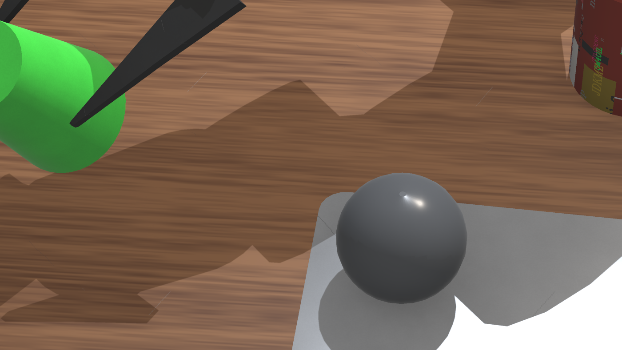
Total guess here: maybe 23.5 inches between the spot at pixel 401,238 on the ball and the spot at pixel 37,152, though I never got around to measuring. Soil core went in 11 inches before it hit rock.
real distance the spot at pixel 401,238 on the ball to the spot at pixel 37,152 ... 7.5 inches
